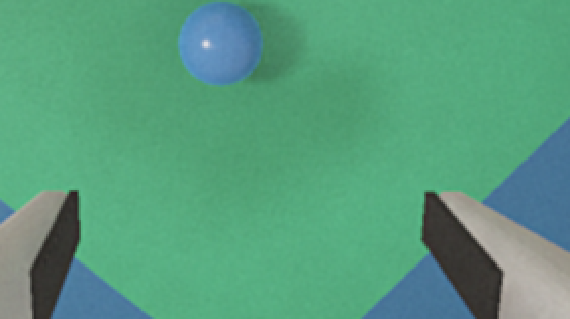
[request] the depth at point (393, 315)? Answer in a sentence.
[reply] Seen from the camera, point (393, 315) lies at a depth of 46.8 cm.
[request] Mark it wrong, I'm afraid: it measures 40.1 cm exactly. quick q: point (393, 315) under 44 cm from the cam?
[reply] yes
